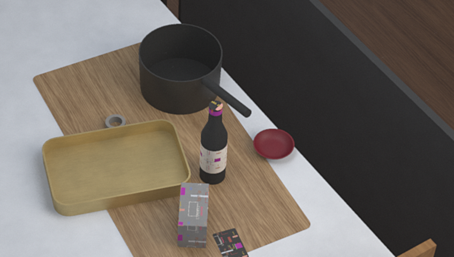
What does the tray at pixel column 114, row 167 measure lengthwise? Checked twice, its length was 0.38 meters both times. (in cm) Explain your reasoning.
Physical size ≈ 38.0 cm (given)
Answer: 38.0 cm
